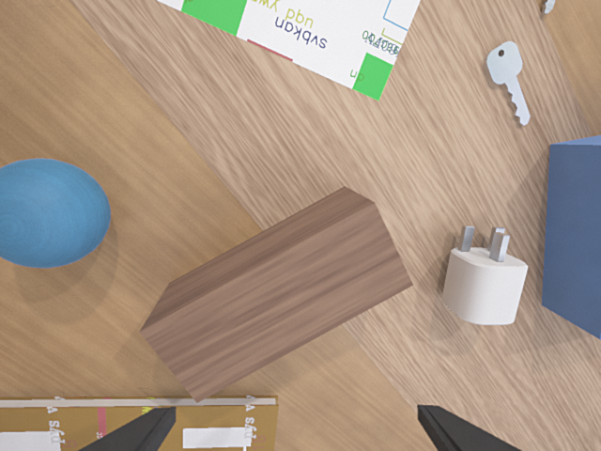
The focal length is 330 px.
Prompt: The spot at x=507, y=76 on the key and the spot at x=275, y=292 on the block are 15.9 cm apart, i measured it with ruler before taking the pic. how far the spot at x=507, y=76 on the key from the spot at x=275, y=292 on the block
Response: 15.9 cm.

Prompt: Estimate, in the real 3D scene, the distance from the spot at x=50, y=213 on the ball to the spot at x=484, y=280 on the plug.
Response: Approx. 19.2 cm.

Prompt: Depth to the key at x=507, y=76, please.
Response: Approx. 16.6 cm.

